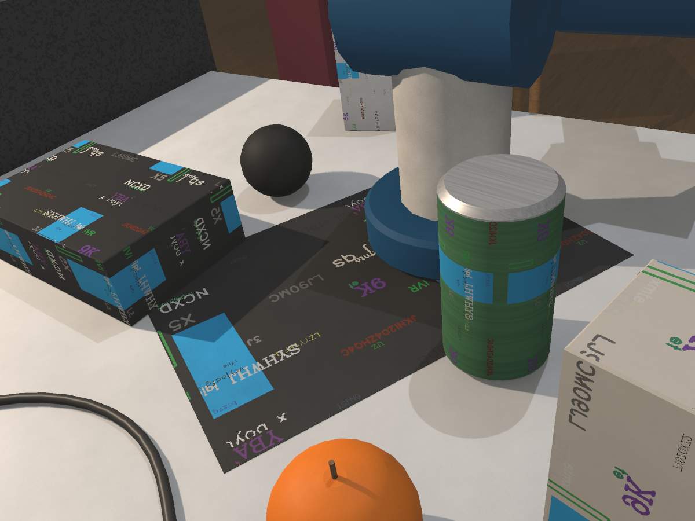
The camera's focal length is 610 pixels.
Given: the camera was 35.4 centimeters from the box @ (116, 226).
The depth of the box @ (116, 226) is 35.4 centimeters.
